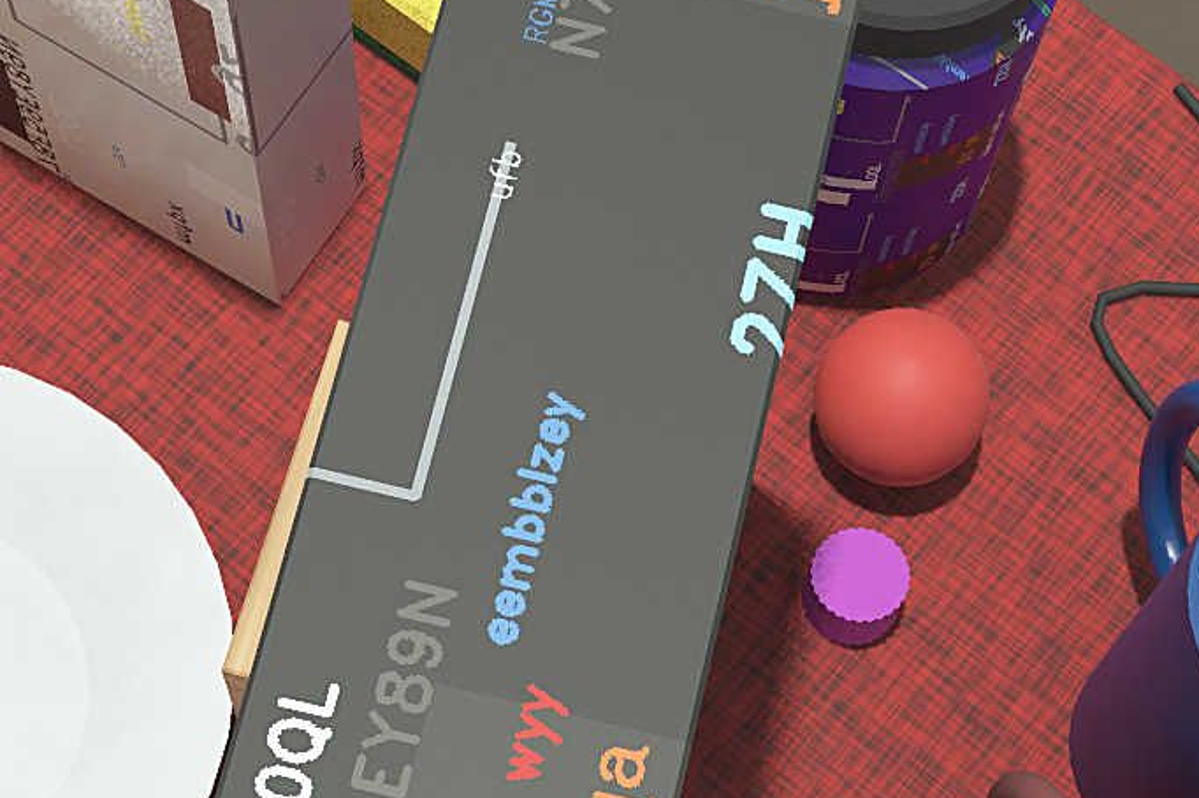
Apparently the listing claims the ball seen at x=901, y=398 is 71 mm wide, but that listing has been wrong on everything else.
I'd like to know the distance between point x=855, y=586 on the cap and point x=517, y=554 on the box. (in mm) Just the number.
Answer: 299
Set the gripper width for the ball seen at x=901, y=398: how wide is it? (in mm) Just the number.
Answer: 41
